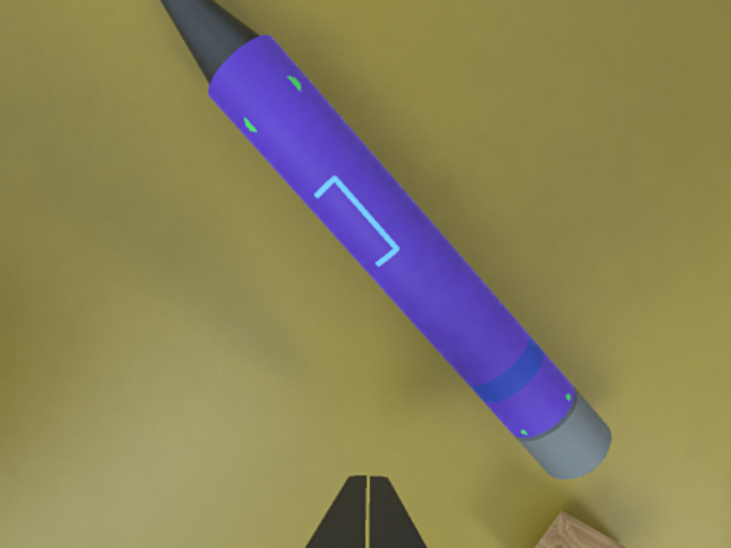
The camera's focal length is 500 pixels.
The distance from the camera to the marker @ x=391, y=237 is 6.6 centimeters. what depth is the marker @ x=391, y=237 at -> 6.6 centimeters
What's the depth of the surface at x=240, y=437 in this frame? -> 8.3 centimeters
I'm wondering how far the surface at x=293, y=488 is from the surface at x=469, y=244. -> 5.1 centimeters
